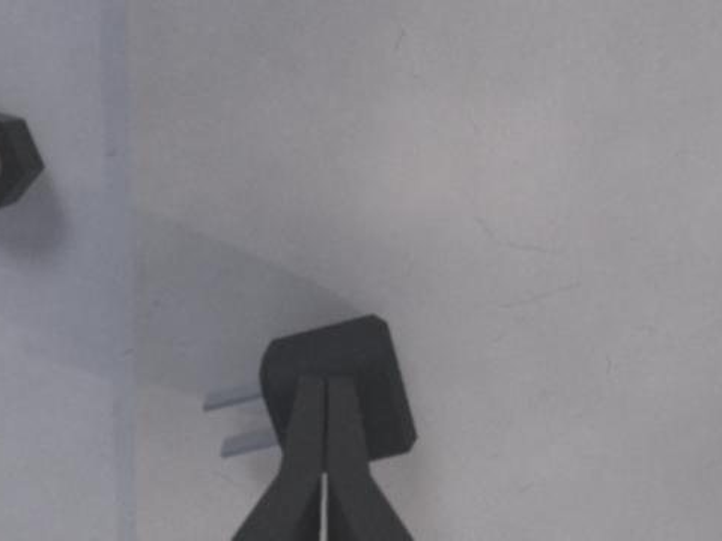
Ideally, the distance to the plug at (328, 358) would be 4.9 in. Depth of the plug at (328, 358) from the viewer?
5.1 in
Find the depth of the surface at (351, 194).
5.5 in
